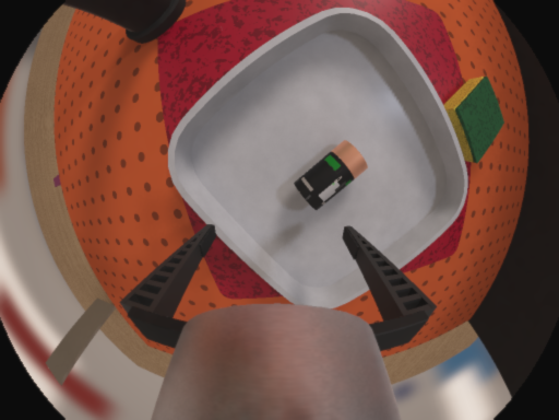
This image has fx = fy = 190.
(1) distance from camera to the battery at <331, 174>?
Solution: 14.5 centimeters
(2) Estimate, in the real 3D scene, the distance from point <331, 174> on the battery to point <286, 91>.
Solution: 9 centimeters
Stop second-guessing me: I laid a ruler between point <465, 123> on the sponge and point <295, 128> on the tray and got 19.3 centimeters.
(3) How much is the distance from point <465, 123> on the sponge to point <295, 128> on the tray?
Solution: 19.3 centimeters
